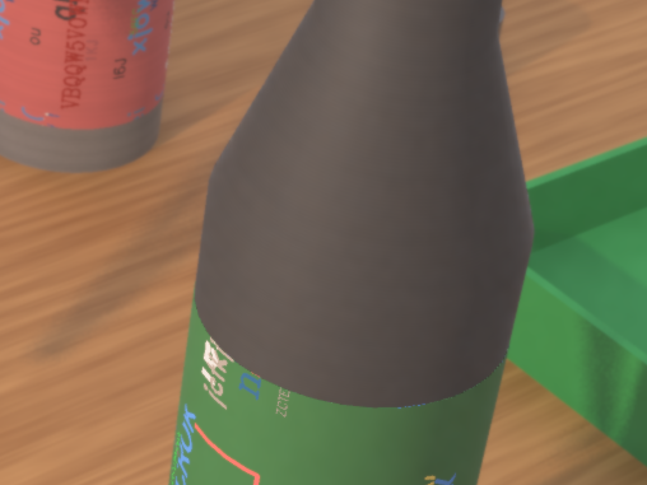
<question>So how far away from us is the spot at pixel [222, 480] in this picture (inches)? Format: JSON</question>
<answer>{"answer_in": 16.8}</answer>
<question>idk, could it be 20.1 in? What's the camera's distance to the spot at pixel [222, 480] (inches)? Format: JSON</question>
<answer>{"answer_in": 16.8}</answer>
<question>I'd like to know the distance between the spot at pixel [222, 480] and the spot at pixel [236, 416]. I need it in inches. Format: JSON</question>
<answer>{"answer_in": 0.6}</answer>
